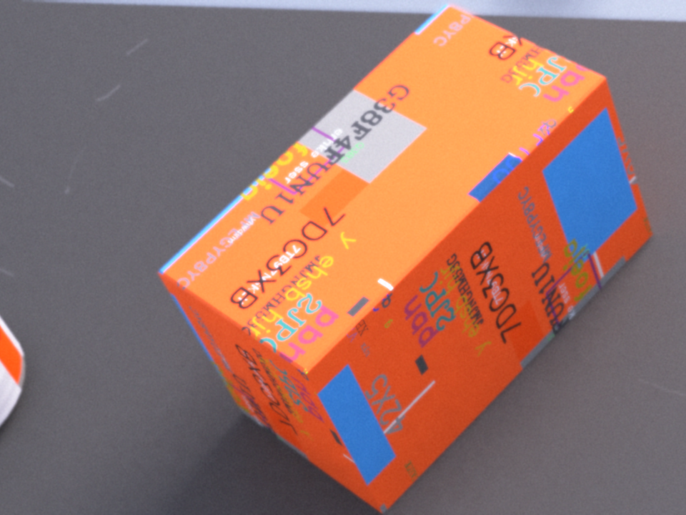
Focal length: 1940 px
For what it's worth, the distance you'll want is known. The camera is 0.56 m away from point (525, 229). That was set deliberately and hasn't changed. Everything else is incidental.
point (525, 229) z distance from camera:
0.56 m
